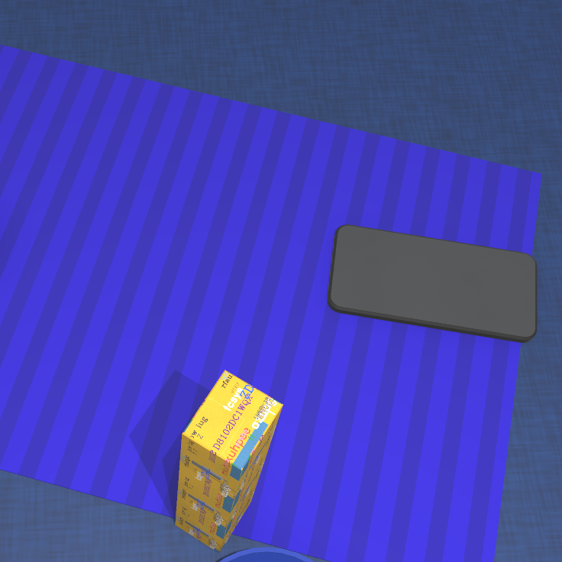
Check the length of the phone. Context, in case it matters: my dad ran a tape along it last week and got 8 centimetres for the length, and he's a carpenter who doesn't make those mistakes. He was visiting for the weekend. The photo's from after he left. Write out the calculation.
Actual size ~ 8.0 cm (your figure)
There's nothing to calculate: the length is 8.0 cm.
